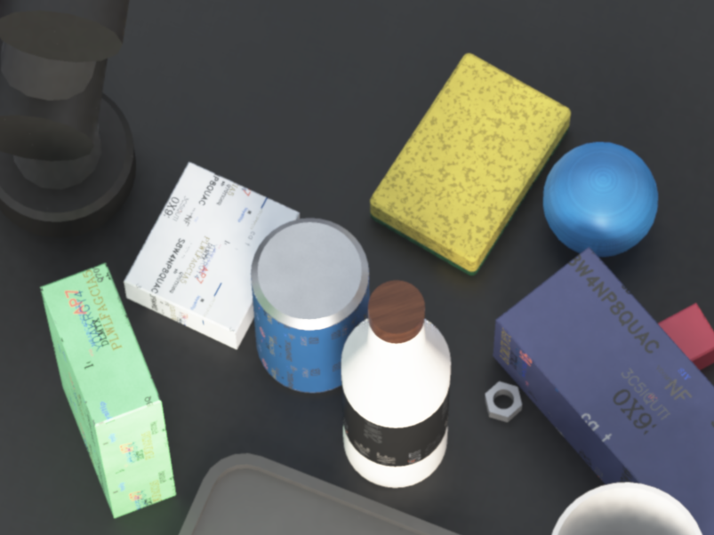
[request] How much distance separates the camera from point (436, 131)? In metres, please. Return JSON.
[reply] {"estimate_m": 2.53}
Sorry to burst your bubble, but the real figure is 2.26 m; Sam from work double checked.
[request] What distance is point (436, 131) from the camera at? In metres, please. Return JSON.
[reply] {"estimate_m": 2.26}
